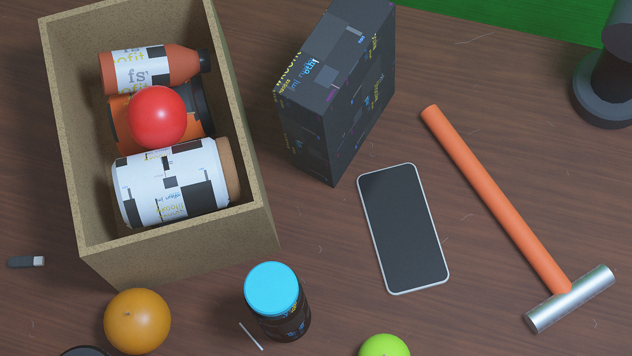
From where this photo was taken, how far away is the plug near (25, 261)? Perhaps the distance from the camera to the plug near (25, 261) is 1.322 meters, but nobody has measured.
roughly 1.136 meters
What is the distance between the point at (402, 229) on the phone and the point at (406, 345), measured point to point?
roughly 0.148 meters
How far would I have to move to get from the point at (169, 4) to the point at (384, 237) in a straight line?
roughly 0.381 meters
